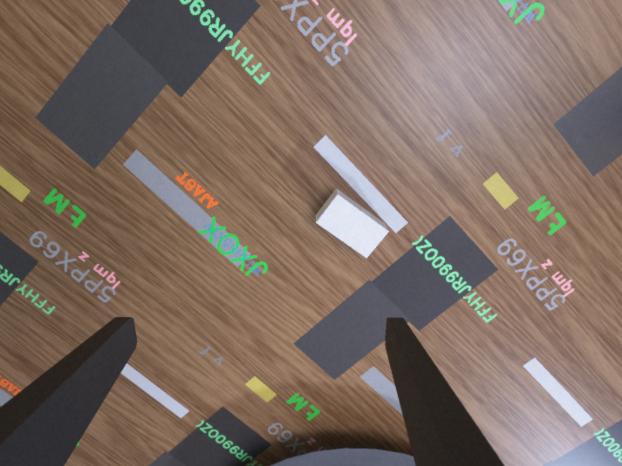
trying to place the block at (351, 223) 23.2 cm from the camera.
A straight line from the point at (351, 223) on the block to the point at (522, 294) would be 12.6 cm long.
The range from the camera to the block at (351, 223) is 22.3 cm.
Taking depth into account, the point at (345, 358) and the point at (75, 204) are 19.9 cm apart.
